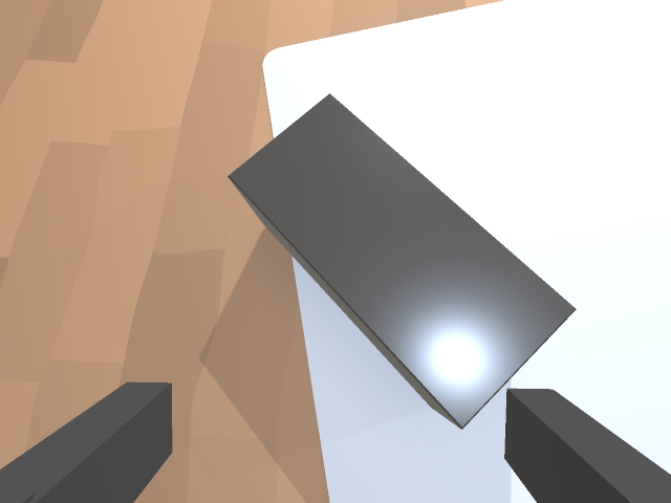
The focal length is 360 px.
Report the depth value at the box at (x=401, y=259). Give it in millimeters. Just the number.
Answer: 159
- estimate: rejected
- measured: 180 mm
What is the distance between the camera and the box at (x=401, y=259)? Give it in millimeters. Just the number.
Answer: 180
